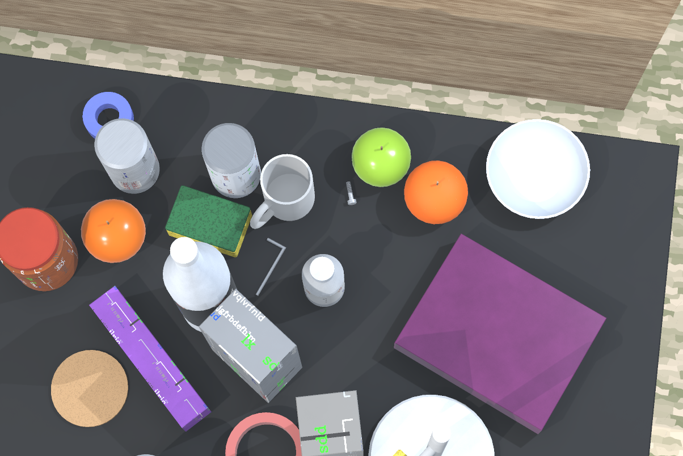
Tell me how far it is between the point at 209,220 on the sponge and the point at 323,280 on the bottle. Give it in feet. 0.6
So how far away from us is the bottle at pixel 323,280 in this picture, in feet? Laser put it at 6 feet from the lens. 6
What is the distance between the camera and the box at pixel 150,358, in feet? 6.1
